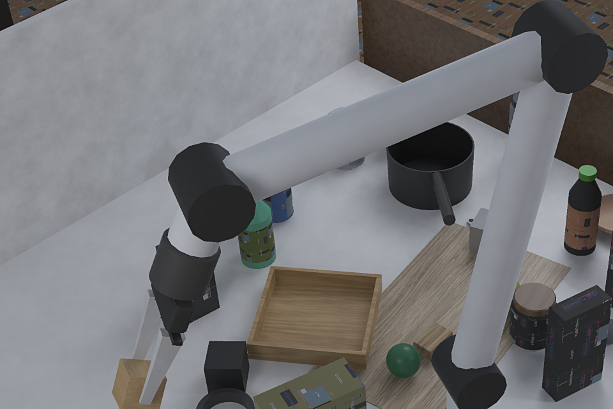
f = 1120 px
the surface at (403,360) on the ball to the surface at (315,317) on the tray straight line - 22 cm
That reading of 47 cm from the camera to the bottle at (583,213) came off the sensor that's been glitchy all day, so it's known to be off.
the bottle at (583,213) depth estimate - 197 cm
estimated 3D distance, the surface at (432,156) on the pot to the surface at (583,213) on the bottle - 40 cm
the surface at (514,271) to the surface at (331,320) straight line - 53 cm
